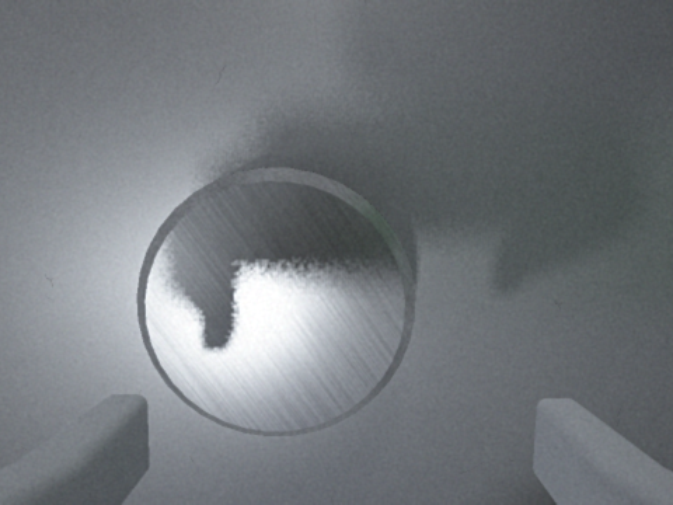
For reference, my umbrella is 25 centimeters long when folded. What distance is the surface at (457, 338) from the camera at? about 17.8 centimeters
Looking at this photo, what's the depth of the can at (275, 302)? about 13.8 centimeters
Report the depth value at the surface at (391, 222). about 17.1 centimeters
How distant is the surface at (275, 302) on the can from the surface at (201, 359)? about 2.8 centimeters
